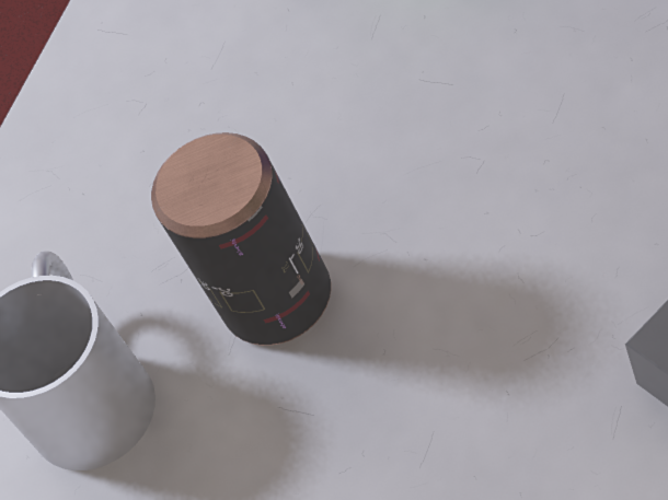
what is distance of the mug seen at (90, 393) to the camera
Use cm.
Approx. 100.1 cm

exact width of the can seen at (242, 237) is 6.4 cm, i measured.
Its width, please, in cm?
6.4 cm

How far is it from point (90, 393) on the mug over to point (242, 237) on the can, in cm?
Approx. 11.9 cm

